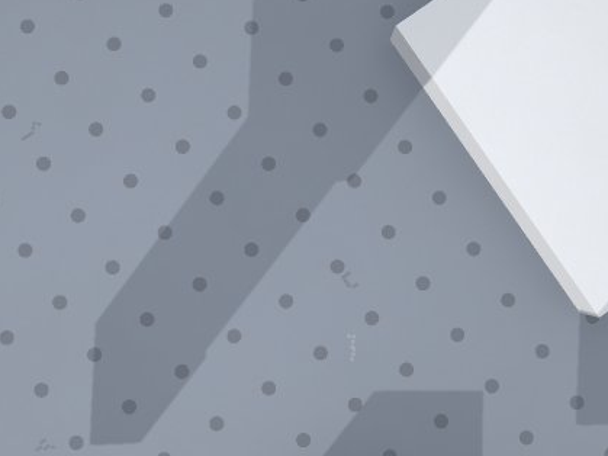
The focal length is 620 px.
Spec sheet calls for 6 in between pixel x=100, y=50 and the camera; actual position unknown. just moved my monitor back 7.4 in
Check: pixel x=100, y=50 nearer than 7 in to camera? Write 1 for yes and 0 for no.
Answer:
1
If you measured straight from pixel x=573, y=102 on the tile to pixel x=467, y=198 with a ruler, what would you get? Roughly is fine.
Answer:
Approx. 1 in
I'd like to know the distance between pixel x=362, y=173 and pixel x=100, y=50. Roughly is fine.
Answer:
Approx. 2 in
